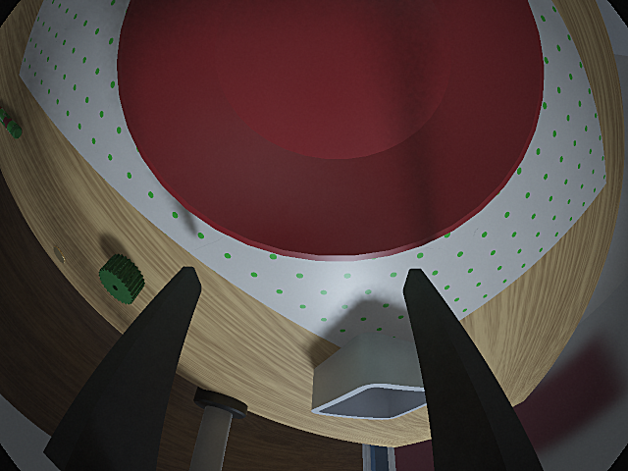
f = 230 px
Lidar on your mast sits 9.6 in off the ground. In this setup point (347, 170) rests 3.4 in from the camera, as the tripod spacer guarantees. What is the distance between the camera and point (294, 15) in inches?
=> 2.2
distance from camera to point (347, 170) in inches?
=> 3.4
